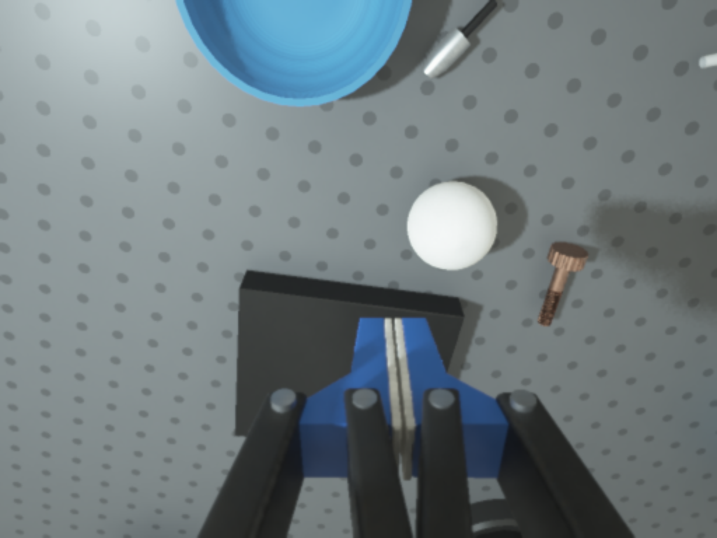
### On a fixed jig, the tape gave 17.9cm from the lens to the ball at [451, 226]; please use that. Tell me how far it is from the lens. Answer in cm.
17.9 centimeters.

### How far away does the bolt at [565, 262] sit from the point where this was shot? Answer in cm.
20.8 centimeters.

